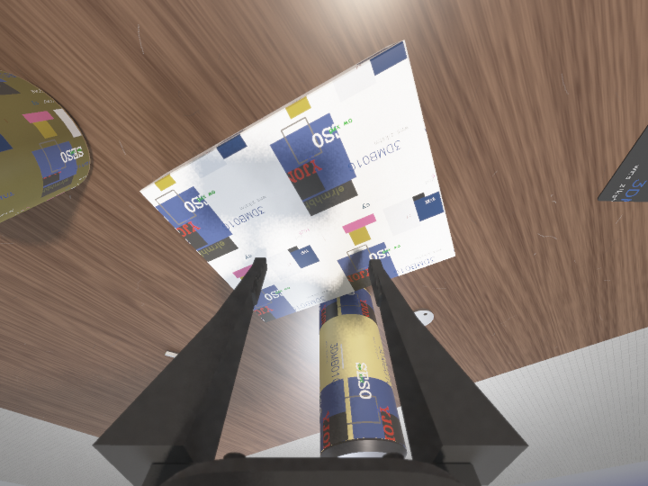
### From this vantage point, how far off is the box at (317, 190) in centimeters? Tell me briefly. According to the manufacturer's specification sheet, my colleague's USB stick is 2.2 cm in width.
15.9 centimetres, roughly.

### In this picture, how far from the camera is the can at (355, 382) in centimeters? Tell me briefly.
Approximately 16.5 centimetres.

